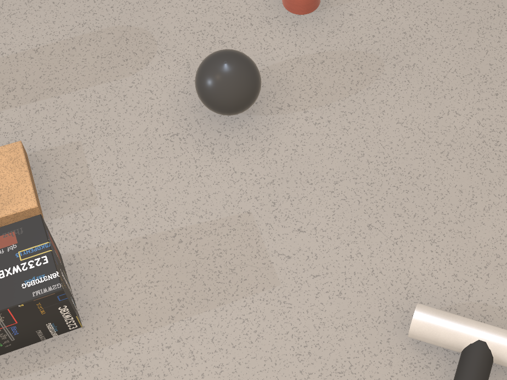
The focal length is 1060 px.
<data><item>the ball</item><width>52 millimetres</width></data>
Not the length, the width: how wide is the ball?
52 millimetres.
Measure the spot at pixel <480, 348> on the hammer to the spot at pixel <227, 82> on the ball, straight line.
Approximately 286 millimetres.
